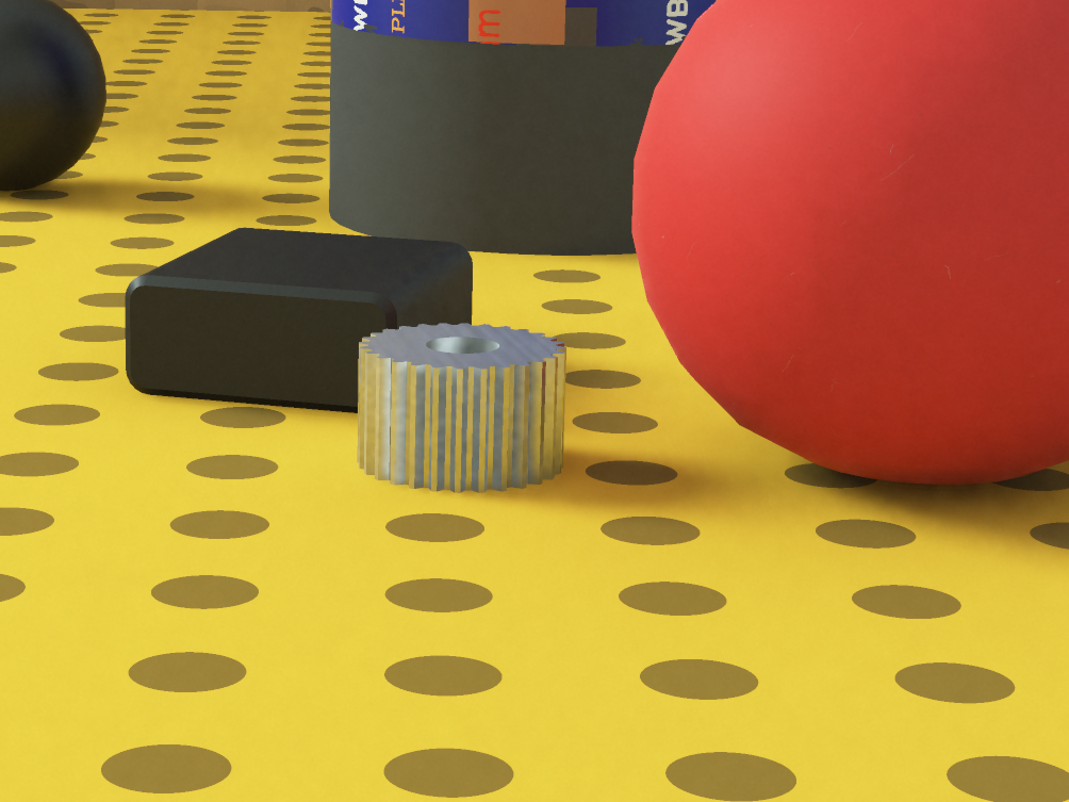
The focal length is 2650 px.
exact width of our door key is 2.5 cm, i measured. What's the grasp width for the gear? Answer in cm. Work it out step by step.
Depth ≈ 35.2 cm
Opposite edges: (358, 405), (564, 410)
Apparent span = sqrt((564 - 358)^2 + (410 - 405)^2) = 206 px
Physical span = depth * apparent span / focal length = 35.2 * 206 / 2650 = 2.7 cm
